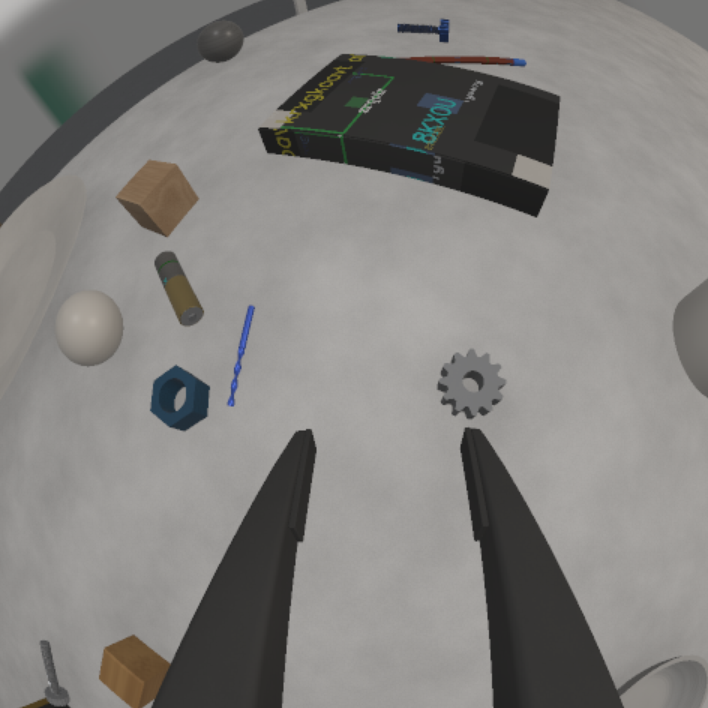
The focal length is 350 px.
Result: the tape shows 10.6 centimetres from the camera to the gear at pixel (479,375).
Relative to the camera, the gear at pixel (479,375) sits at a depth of 10.6 centimetres.
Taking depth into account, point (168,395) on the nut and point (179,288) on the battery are 4.2 centimetres apart.
